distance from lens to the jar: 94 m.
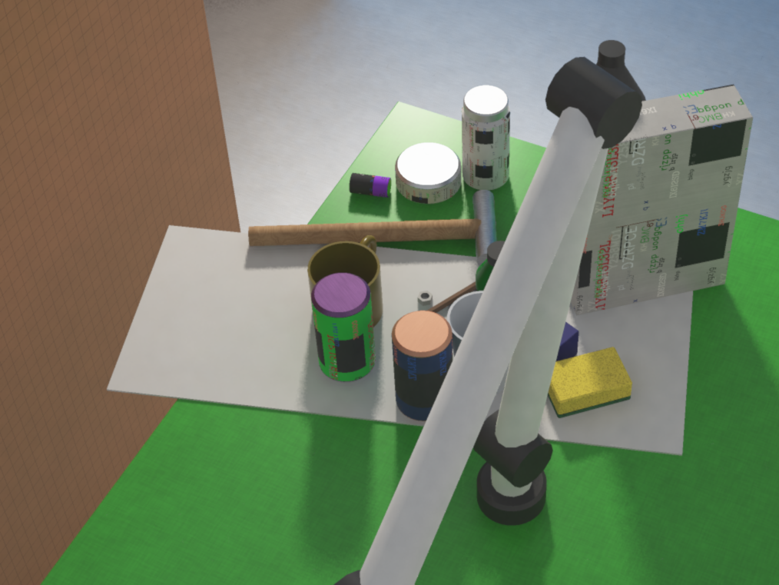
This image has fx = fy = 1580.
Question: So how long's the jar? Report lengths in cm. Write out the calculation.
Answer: 94 m can't be right, so I'll go by the picture.
Depth ≈ 199.1 cm
Edges: (485, 86), (485, 189)
Size in pixels = 189 - 86 = 103 px
Physical size = depth · size in pixels / focal length = 199.1 · 103 / 1580 = 13.0 cm
